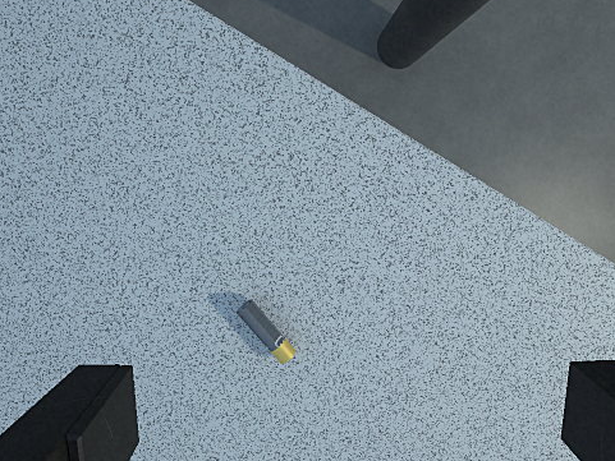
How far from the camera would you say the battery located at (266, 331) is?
310mm.

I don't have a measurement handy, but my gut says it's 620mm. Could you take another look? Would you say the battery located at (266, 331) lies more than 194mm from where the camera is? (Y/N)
Y.

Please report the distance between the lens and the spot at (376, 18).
884mm.

